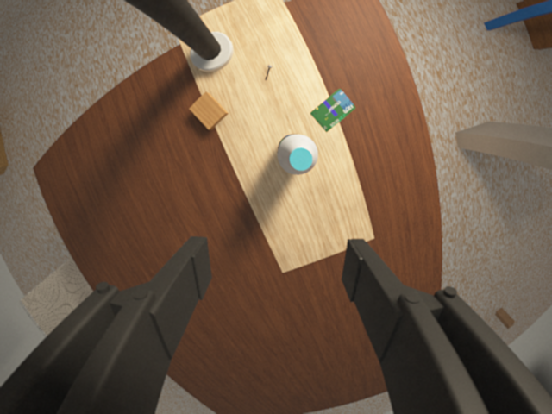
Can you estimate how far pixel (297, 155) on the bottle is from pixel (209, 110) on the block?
24.1cm
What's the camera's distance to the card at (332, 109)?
44.2cm
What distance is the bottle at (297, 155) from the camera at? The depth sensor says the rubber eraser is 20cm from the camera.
29.4cm
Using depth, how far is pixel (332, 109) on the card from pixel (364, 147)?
10.5cm
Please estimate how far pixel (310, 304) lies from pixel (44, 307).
203.8cm
